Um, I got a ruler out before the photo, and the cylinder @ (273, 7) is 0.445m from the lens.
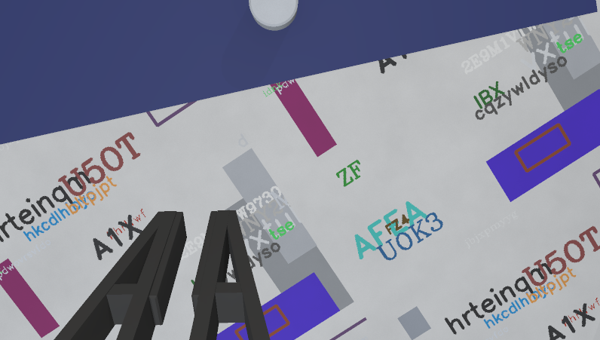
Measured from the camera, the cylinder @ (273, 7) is 0.445m away.
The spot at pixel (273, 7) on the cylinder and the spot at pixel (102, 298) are 0.373m apart.
